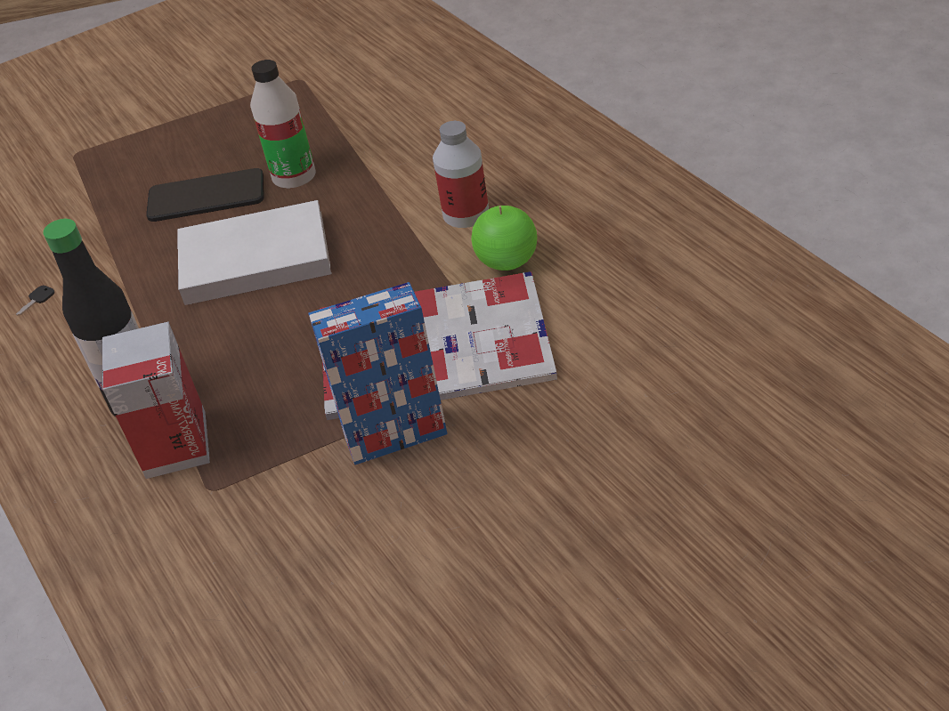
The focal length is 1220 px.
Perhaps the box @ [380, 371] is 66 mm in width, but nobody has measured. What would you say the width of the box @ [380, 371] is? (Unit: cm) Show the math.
Depth ≈ 113.0 cm
Edges: (330, 388), (431, 358)
Apparent size = √((431 − 330)² + (388 − 358)²) = 105 px
Real size = depth × apparent size / focal length = 113.0 × 105 / 1220 = 9.7 cm
